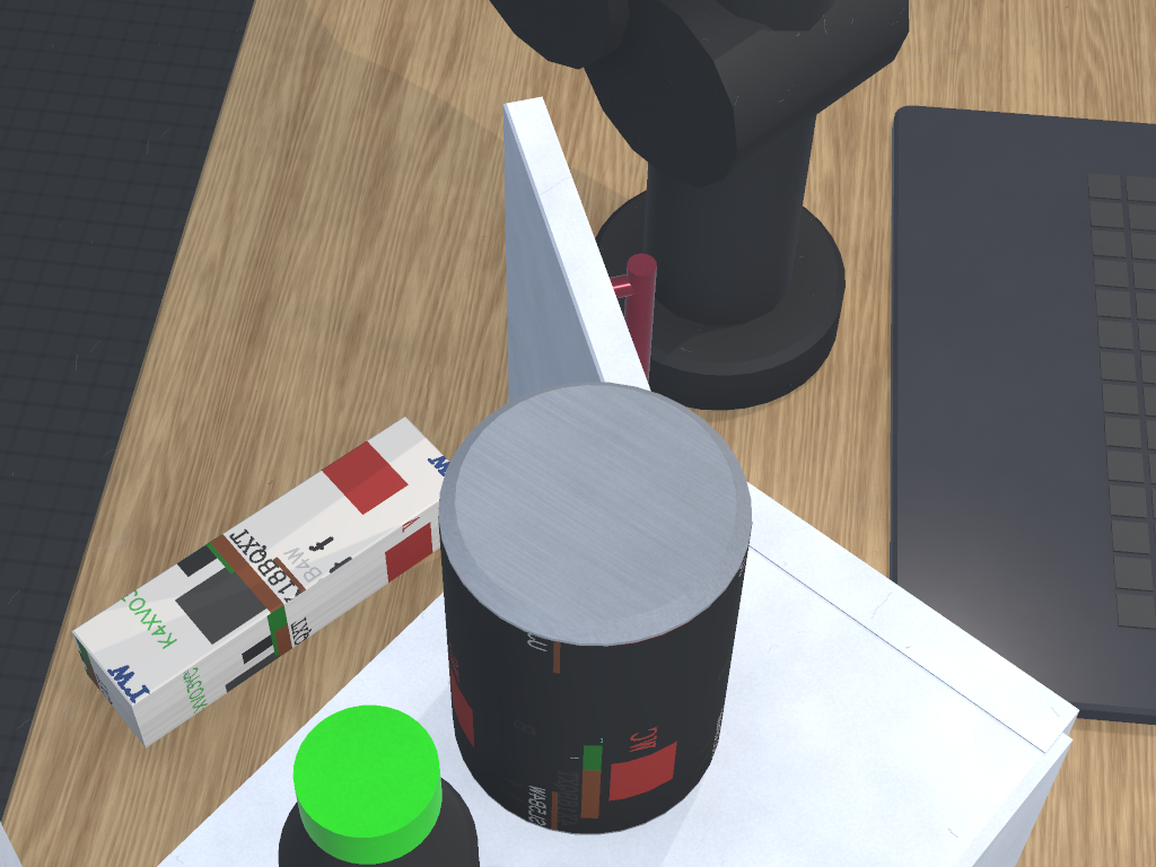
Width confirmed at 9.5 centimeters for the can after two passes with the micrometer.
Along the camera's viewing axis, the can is 63.6 centimeters out.
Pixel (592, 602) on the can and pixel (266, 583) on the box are 56.7 centimeters apart.
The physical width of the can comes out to 9.5 centimeters.
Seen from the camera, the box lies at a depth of 117.3 centimeters.
